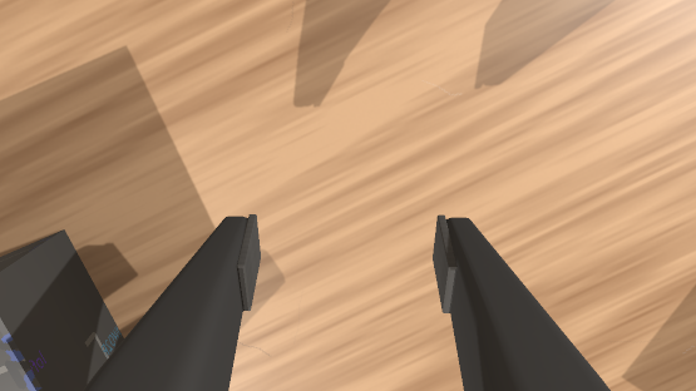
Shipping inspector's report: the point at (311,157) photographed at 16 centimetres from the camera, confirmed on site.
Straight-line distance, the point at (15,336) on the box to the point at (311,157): 8.3 centimetres.
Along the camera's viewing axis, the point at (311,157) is 16 centimetres out.
